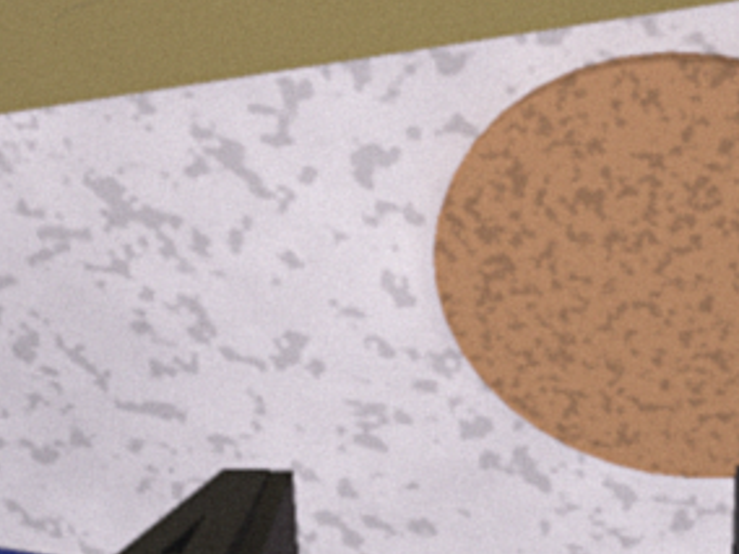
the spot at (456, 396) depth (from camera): 26.2 centimeters
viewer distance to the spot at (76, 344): 28.6 centimeters
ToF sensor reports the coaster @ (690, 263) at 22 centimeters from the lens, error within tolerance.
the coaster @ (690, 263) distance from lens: 22 centimeters
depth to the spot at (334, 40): 21.9 centimeters
